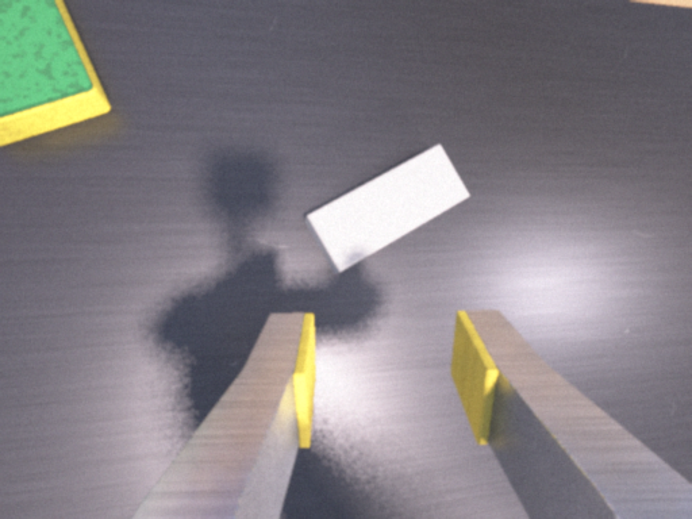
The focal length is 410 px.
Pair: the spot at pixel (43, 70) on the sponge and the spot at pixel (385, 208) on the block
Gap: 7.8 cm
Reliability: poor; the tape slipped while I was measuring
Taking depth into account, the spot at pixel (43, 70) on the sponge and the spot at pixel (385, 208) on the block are 19.3 cm apart.
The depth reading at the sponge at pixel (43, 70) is 20.7 cm.
